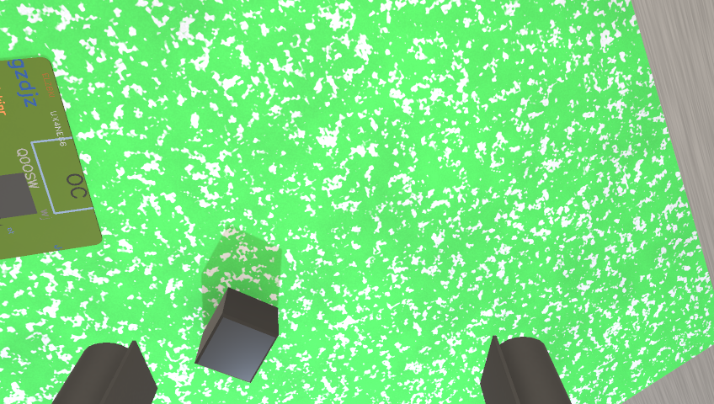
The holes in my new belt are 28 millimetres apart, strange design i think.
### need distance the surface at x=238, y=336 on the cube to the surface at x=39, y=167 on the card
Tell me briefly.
Around 118 millimetres.

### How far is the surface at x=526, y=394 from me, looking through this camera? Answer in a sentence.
Its depth is about 95 millimetres.

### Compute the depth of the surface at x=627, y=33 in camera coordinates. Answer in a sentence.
Its depth is about 227 millimetres.

